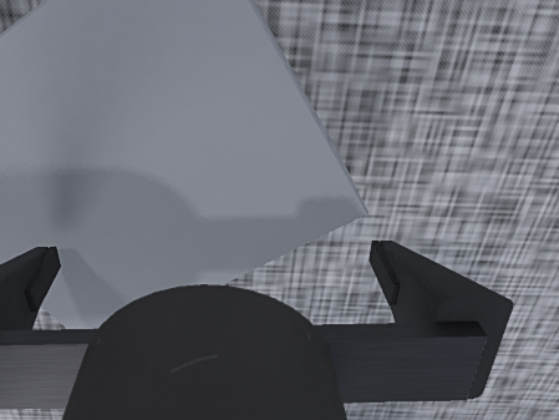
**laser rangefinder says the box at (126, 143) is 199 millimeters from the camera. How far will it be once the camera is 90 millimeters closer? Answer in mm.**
109

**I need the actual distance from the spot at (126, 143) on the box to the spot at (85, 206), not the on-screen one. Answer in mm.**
39

